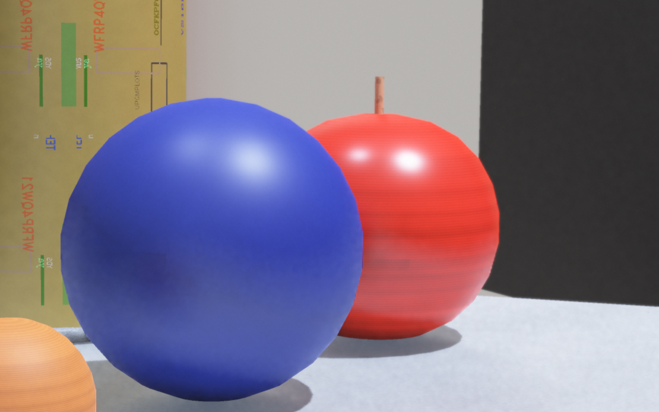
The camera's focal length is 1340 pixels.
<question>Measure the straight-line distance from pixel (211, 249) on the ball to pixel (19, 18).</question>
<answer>The straight-line distance between pixel (211, 249) on the ball and pixel (19, 18) is 4.4 in.</answer>
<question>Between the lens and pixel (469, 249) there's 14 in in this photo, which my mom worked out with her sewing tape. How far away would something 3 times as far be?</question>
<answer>It works out to 42 in.</answer>
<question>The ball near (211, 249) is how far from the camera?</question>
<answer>In camera coordinates, the ball near (211, 249) has a depth of 10.7 in.</answer>
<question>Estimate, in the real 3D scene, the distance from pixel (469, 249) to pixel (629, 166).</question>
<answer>Taking depth into account, pixel (469, 249) and pixel (629, 166) are 191.6 in apart.</answer>
